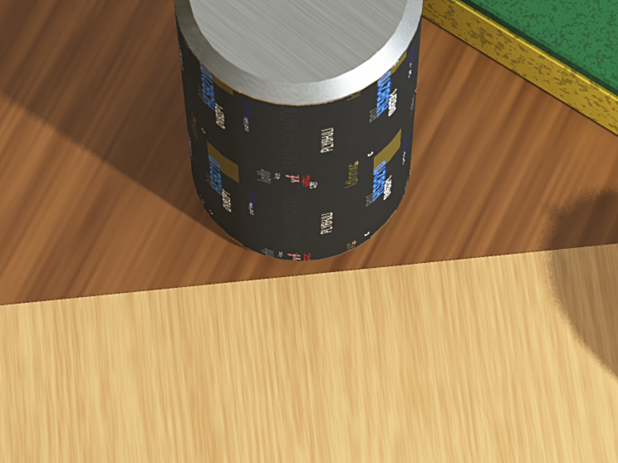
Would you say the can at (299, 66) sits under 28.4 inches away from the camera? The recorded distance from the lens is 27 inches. yes
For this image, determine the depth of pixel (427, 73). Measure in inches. 31.9 inches from the camera.
